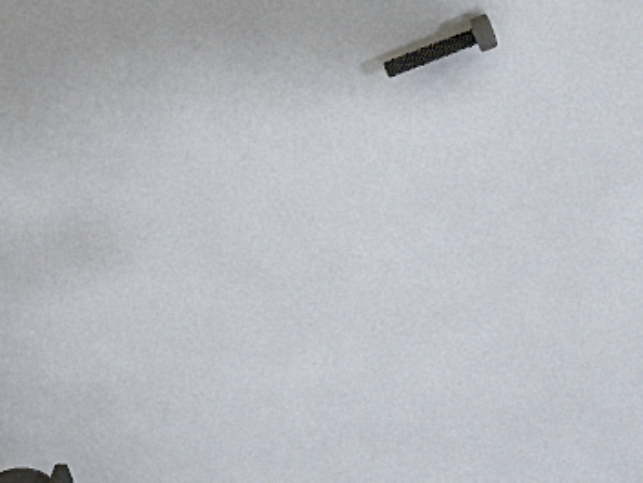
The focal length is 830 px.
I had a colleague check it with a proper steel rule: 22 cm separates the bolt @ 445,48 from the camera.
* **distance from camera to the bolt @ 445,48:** 22 cm
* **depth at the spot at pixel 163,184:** 27 cm
